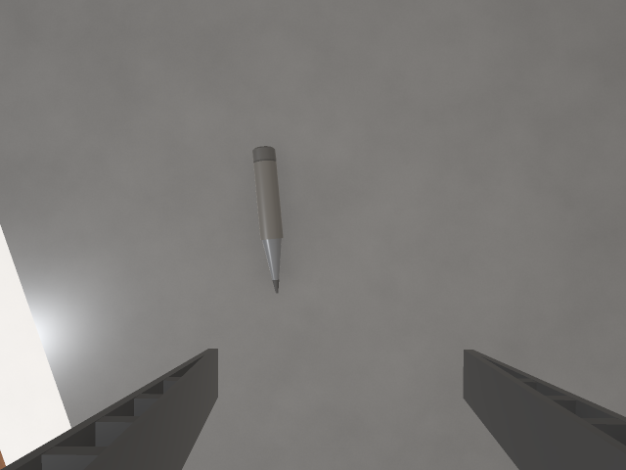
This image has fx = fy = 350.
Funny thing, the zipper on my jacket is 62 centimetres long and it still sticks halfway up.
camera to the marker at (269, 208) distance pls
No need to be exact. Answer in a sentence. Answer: The marker at (269, 208) has a depth from the camera of 20 centimetres.
